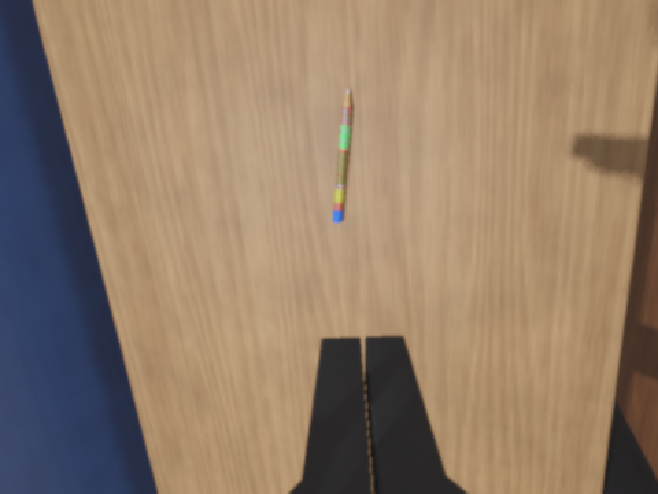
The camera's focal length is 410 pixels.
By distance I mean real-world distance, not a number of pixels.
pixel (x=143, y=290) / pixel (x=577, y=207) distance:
17.8 inches.
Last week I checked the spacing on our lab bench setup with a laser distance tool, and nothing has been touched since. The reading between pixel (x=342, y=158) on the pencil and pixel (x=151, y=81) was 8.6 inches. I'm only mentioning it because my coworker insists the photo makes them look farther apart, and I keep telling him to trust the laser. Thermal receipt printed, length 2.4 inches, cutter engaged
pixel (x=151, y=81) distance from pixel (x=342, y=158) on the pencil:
8.6 inches.
